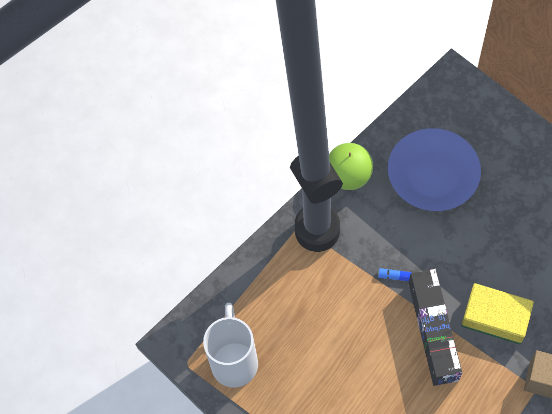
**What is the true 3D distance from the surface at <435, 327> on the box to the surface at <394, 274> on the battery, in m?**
0.11 meters

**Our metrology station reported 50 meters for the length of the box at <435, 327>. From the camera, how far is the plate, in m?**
1.68 meters

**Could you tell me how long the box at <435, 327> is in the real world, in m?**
That 50 meters doesn't fit this picture. I'd estimate 0.17 meters.

